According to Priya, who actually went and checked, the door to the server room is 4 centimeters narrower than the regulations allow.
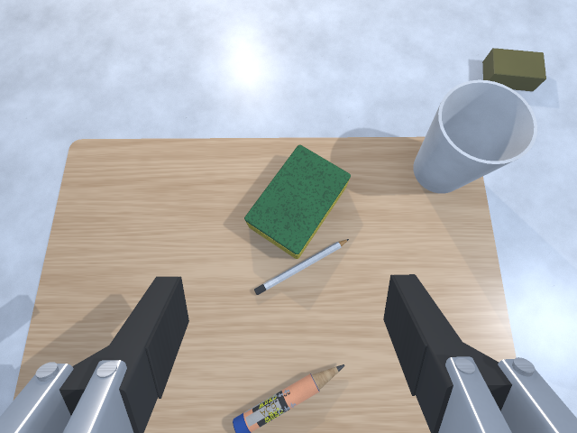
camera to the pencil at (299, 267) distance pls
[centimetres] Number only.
36.6

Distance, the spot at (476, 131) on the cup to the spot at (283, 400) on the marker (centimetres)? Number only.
35

